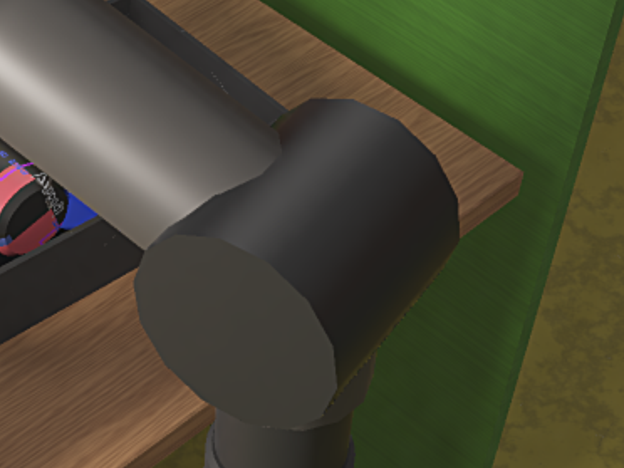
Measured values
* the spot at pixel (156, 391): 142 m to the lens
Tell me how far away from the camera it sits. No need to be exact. Roughly 142 centimeters. The 142 m figure must have the wrong number or unit.
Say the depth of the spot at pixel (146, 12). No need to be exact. 163 centimeters
